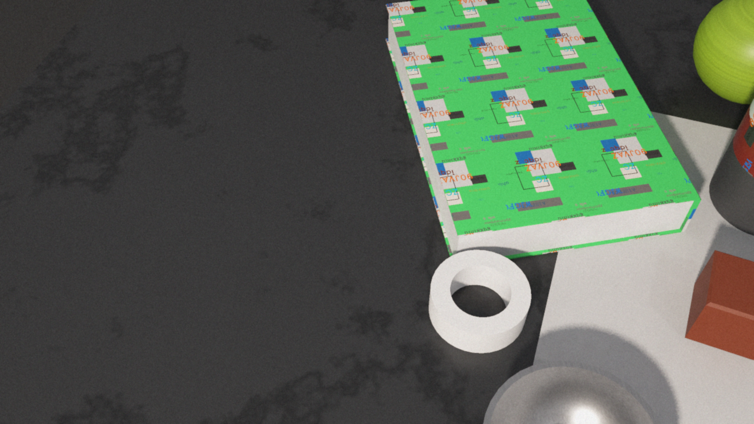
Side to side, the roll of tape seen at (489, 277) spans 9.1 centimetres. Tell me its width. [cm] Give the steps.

True size = 9.1 cm (given)
Answer: 9.1 cm
